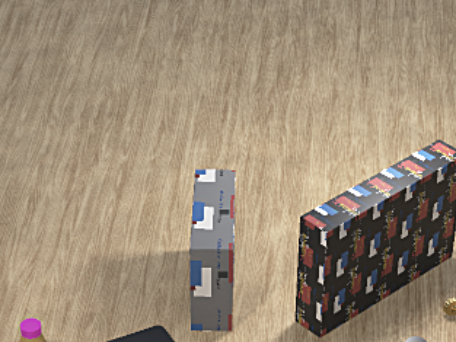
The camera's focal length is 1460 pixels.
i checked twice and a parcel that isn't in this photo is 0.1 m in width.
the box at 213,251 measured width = 0.06 m
